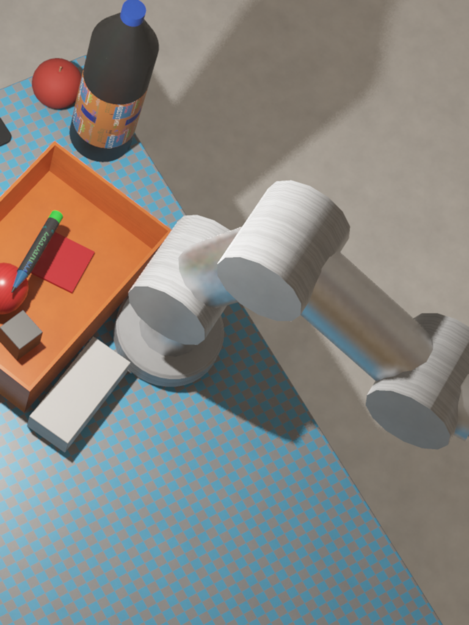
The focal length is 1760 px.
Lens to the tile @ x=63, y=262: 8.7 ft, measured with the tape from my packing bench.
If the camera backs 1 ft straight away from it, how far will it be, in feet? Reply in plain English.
It works out to 9.7 ft.

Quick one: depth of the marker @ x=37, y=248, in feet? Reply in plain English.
The z-distance from the camera to the marker @ x=37, y=248 is 8.4 ft.

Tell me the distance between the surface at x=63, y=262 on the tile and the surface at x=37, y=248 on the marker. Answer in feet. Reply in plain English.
The straight-line distance between the surface at x=63, y=262 on the tile and the surface at x=37, y=248 on the marker is 0.3 ft.

